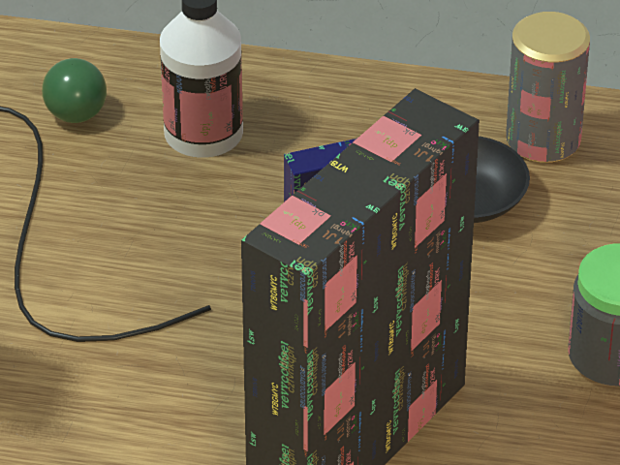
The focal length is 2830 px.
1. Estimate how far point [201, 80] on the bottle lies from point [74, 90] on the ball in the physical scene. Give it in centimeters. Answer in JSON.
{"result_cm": 12}
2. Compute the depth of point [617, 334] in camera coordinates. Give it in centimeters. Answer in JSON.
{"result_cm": 222}
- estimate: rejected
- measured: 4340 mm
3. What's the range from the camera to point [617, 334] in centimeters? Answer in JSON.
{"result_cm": 434}
